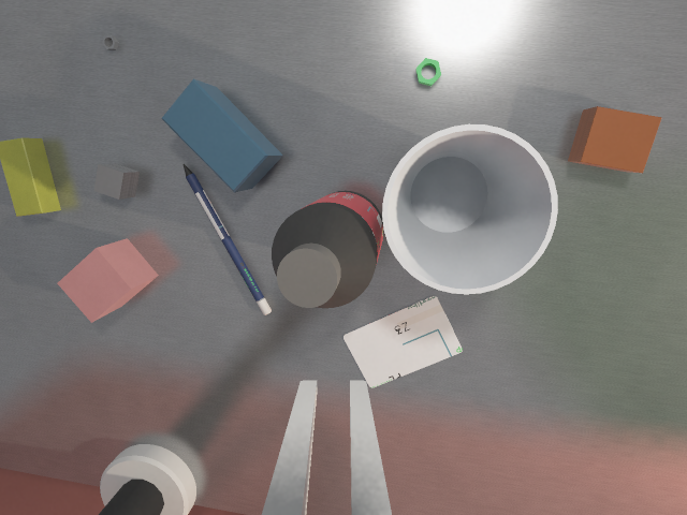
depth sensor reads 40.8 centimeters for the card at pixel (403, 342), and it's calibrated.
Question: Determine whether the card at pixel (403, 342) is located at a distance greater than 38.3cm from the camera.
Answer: Yes.

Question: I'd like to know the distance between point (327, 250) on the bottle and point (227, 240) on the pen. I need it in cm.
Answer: Straight line: 18.5cm.

